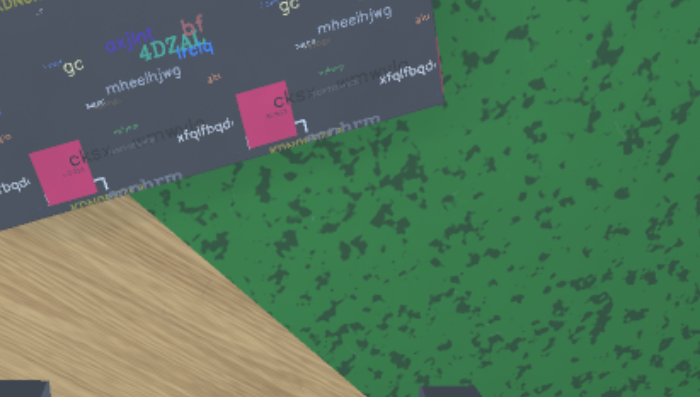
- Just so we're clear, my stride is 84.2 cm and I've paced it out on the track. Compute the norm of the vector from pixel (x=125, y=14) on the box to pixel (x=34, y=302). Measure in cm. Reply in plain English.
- As the crow flies, pixel (x=125, y=14) on the box to pixel (x=34, y=302) is 15.8 cm.
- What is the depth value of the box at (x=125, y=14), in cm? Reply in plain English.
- The distance from the camera to the box at (x=125, y=14) is 32.9 cm.
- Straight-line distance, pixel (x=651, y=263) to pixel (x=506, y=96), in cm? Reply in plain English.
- Measured in 3D, the distance from pixel (x=651, y=263) to pixel (x=506, y=96) is 14 cm.
